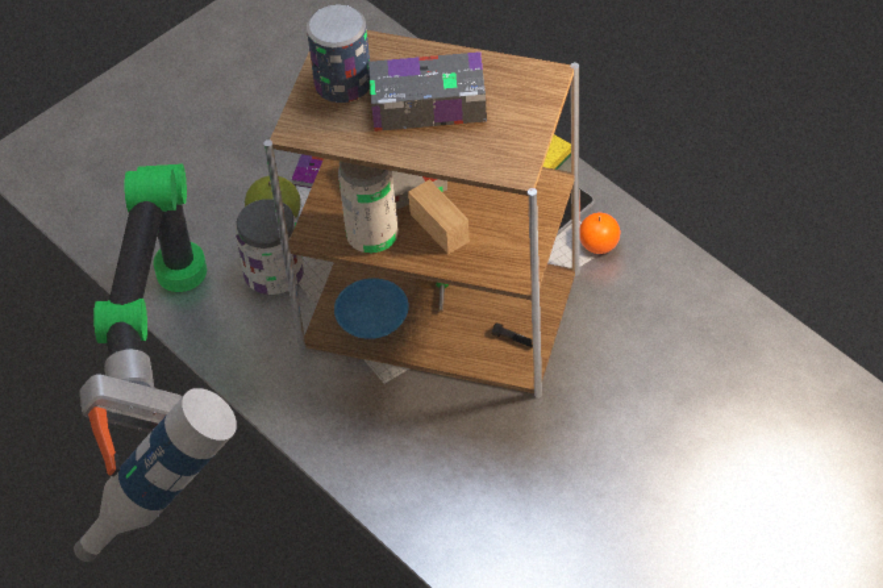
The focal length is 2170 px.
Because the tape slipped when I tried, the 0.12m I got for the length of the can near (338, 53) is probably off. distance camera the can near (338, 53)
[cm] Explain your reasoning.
True size ~ 12.5 cm
Endpoints: (334, 5), (344, 102)
Apparent size = sqrt((344 - 334)**2 + (102 - 5)**2) = 98 px
Distance from the camera = focal length * true size / apparent size = 2170 * 12.5 / 98 = 276.8 cm
